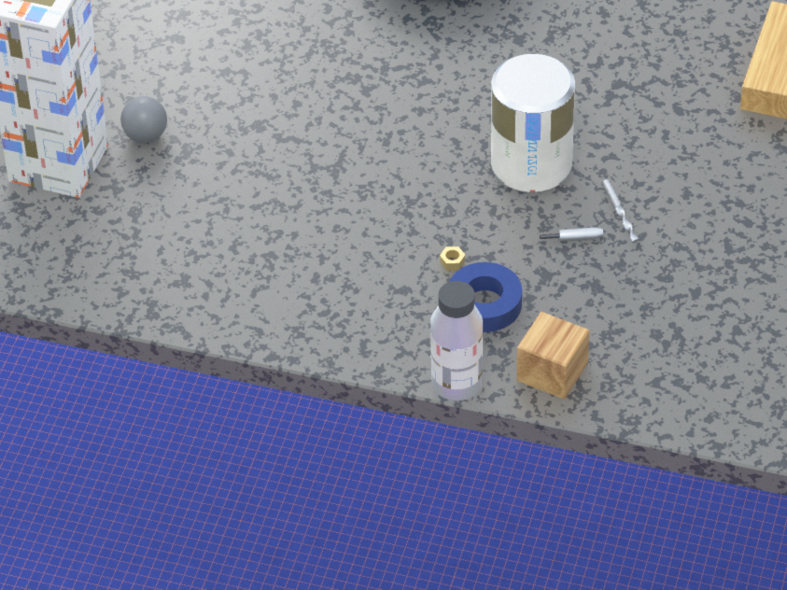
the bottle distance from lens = 2.5 metres
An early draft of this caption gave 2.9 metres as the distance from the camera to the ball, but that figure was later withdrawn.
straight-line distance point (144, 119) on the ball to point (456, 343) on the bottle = 0.4 metres
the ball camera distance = 2.8 metres
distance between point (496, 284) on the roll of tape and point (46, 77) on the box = 0.4 metres
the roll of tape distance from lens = 2.6 metres
